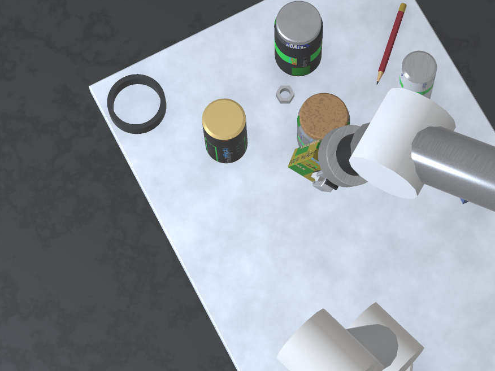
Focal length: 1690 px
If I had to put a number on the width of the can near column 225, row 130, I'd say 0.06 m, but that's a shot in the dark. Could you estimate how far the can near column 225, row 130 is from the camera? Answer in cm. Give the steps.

True size ~ 6.5 cm
Endpoints: (203, 133), (246, 128)
Apparent size = sqrt((246 - 203)**2 + (133 - 128)**2) = 43 px
Distance = focal length * true size / apparent size = 1690 * 6.5 / 43 = 255.5 cm
